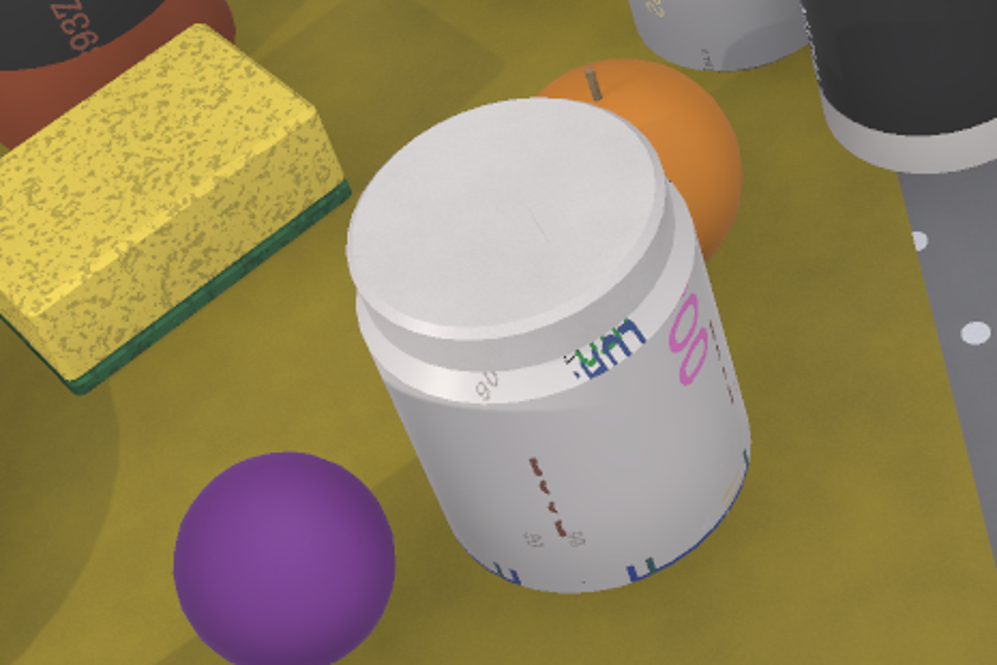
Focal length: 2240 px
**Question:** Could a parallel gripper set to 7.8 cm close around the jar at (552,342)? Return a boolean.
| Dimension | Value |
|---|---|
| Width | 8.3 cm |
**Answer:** false

